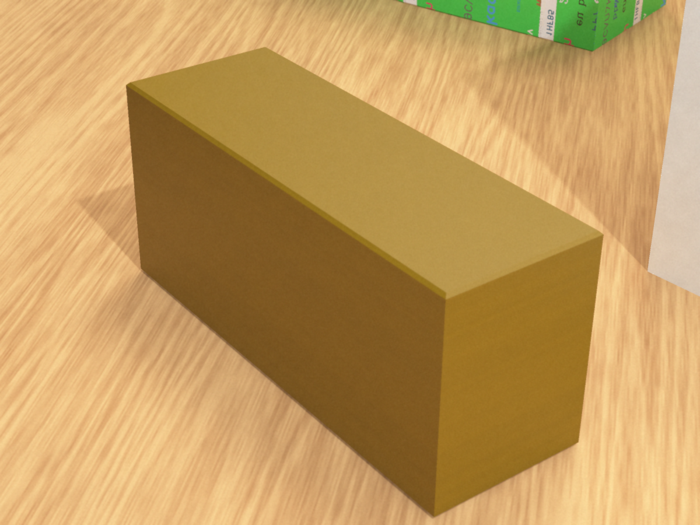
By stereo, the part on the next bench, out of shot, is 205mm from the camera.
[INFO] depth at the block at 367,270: 303mm.
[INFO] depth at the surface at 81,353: 369mm.
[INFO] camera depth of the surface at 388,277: 297mm.
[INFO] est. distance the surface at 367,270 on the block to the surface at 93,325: 110mm.
